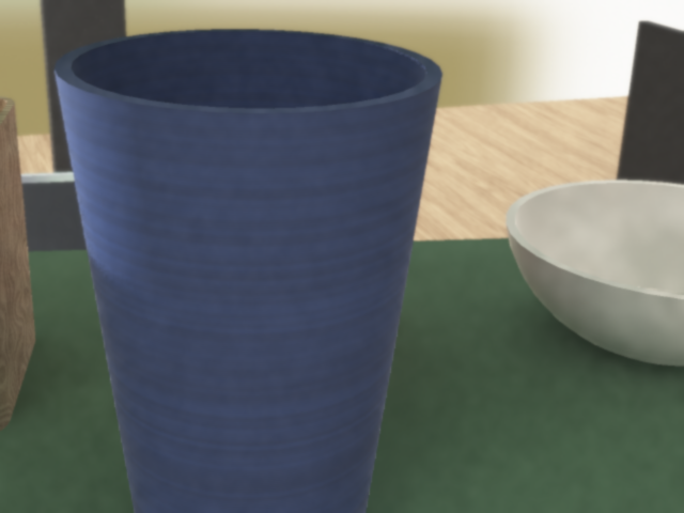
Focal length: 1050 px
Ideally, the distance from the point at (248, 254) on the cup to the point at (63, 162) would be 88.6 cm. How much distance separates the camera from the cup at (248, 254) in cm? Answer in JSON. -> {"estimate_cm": 18.1}
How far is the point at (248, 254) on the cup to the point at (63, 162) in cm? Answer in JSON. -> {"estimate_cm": 297.6}
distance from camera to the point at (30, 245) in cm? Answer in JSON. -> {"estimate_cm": 117.9}
